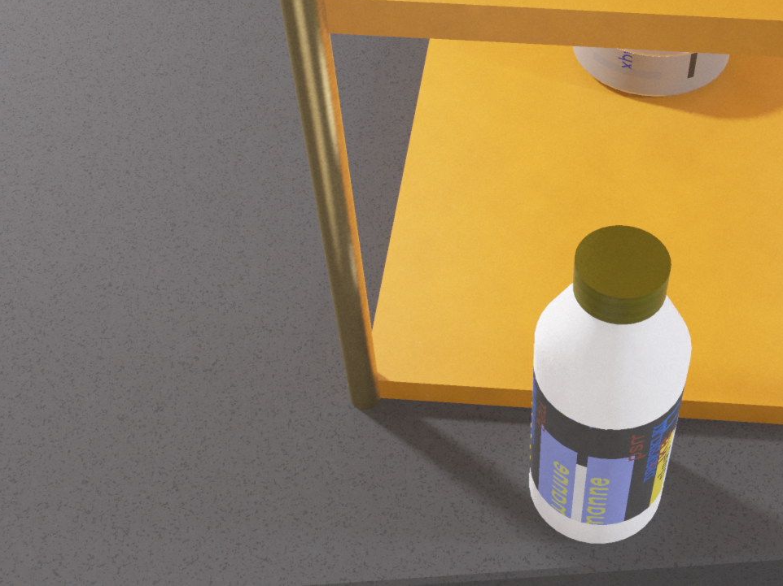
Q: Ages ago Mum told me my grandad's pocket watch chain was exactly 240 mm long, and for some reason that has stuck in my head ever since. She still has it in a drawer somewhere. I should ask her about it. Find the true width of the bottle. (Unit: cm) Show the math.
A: Depth ≈ 37.4 cm
Opposite edges: (533, 380), (683, 388)
Span in the image = sqrt((683 - 533)^2 + (388 - 380)^2) = 150 px
Focal length ≈ 1120 px
Physical span = depth * span in the image / focal length = 37.4 * 150 / 1120 = 5.0 cm
